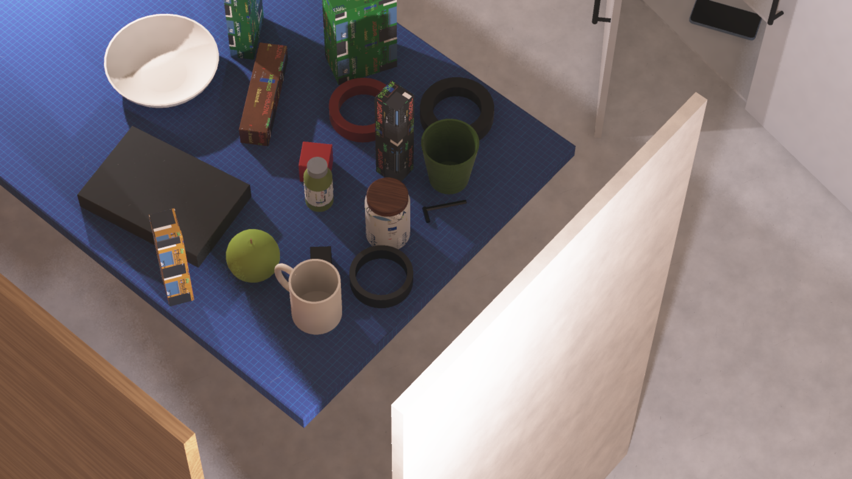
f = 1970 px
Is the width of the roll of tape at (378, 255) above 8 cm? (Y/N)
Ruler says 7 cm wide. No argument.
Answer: N
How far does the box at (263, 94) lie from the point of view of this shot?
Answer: The camera is 229 cm from the box at (263, 94).
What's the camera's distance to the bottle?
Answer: That's 220 cm.
